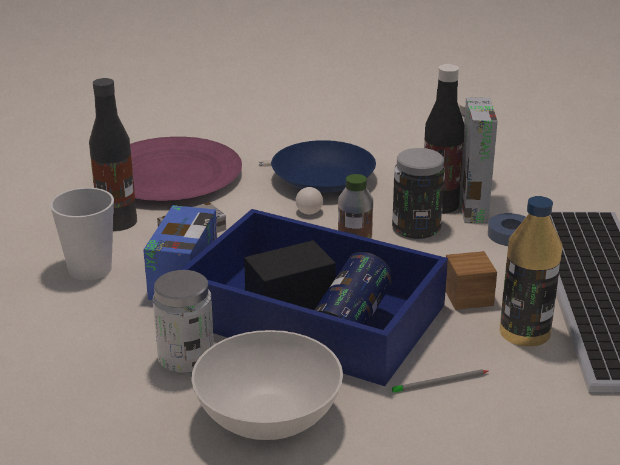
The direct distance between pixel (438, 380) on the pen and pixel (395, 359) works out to 0.06 metres.
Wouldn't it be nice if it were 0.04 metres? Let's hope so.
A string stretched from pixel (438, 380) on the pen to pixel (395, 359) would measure 0.06 metres.
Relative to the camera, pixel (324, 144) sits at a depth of 1.84 metres.
